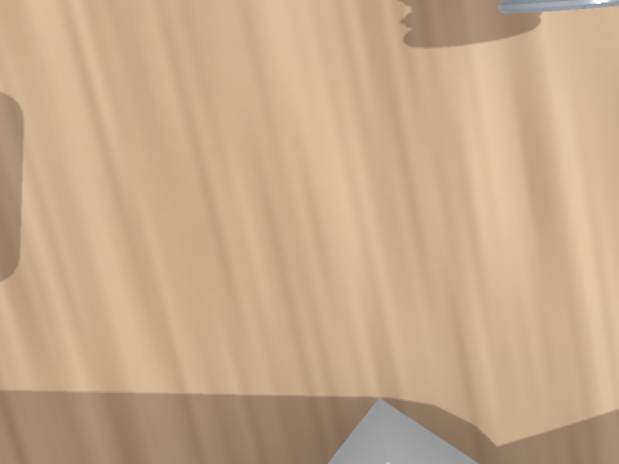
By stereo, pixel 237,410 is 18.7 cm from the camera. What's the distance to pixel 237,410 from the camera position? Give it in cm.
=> 18.7 cm
